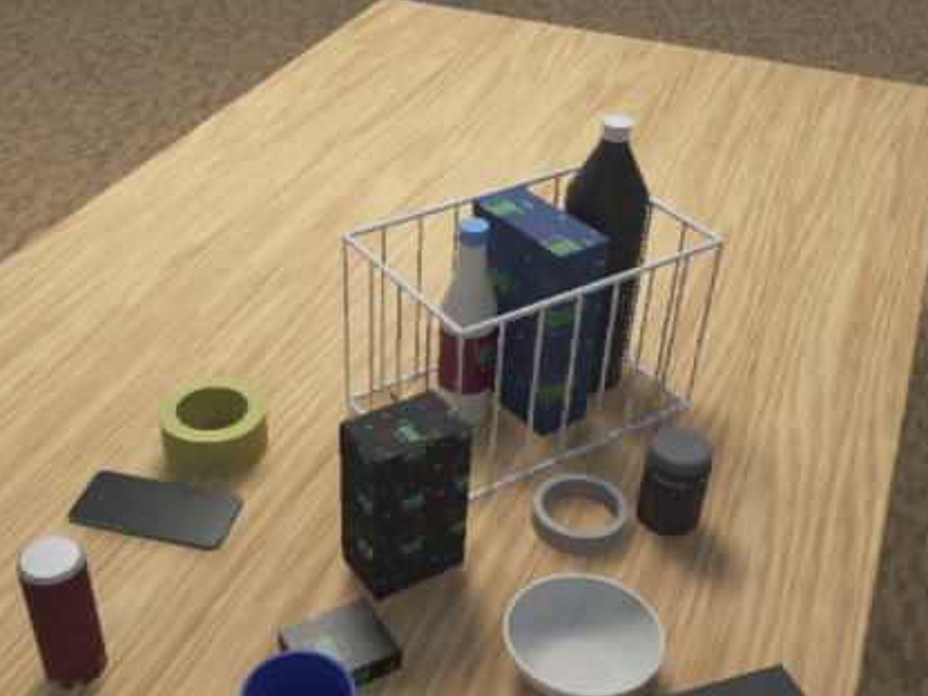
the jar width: 0.058 m
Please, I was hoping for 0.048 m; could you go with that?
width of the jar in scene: 0.058 m
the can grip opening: 0.049 m
